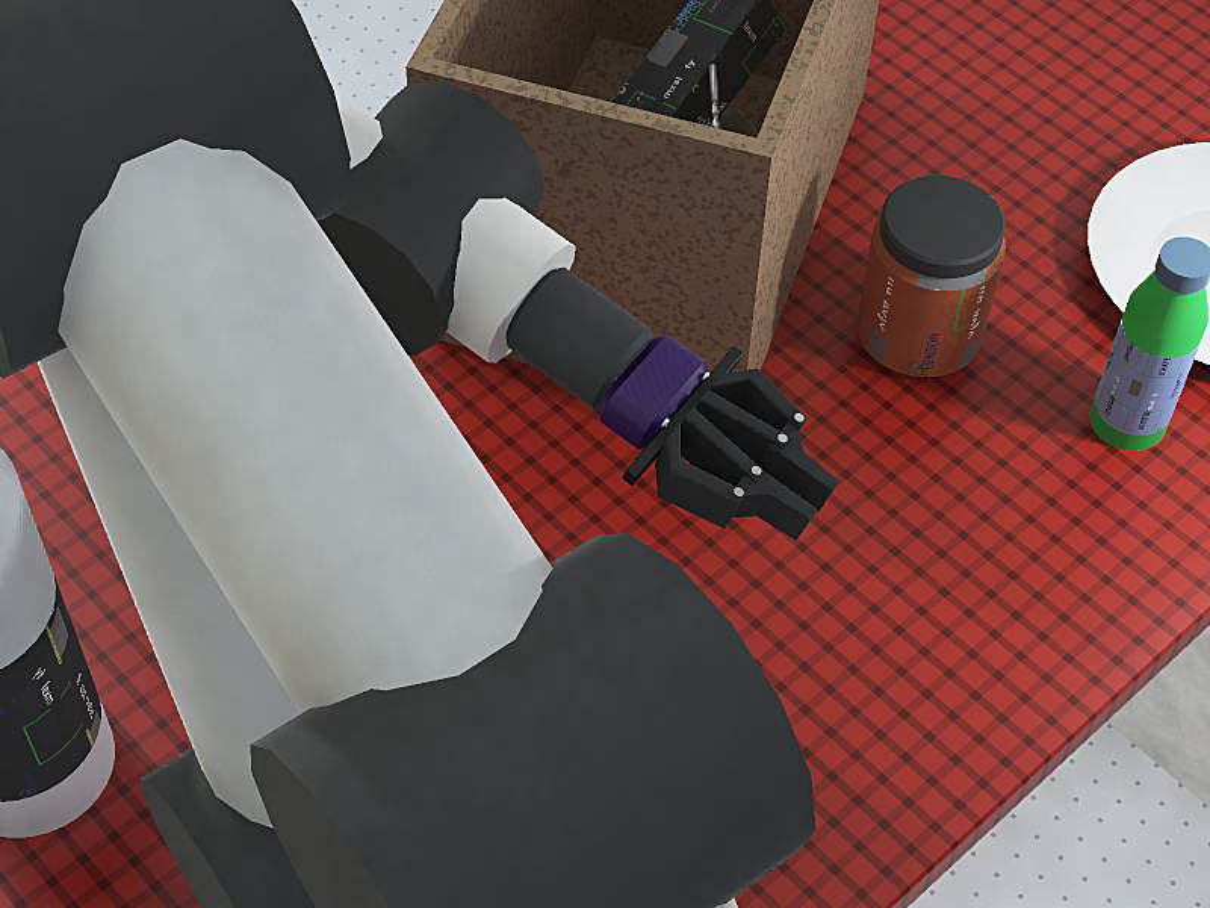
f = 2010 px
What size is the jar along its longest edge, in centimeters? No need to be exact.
12 centimeters.
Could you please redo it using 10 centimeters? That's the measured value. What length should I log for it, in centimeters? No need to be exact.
10 centimeters.
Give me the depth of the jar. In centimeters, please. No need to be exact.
96 centimeters.
